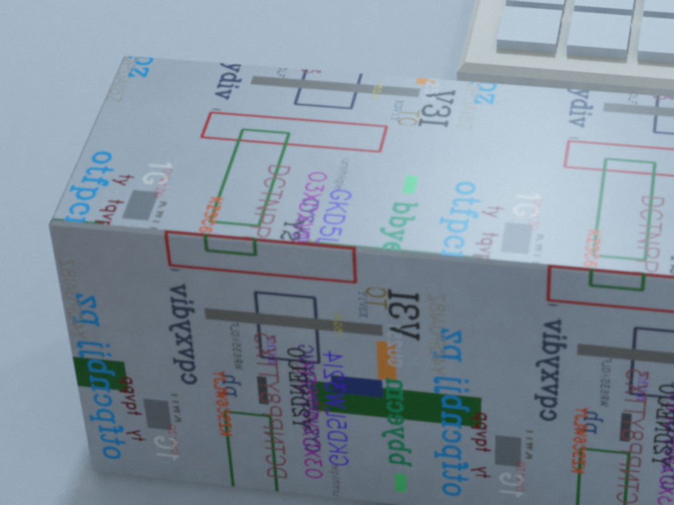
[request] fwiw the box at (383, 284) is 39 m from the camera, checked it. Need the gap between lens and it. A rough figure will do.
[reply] Roughly 39 centimeters. The 39 m figure must have the wrong number or unit.
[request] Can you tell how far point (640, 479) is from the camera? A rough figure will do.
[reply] 41 centimeters
